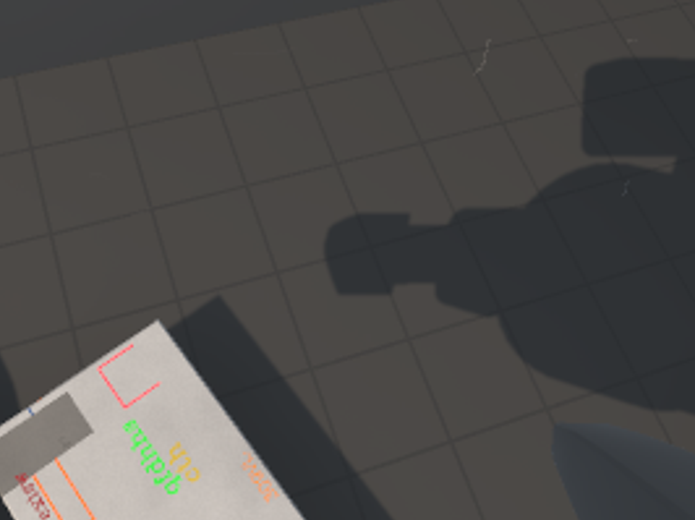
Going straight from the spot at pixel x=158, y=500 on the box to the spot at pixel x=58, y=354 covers 75 mm.
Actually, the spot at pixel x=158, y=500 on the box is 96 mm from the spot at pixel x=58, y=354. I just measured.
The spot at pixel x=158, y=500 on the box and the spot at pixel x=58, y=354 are 96 mm apart.
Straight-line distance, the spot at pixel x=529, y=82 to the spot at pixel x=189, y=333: 246 mm.
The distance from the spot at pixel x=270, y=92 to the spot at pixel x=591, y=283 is 197 mm.
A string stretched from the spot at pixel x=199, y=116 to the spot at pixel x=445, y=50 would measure 152 mm.
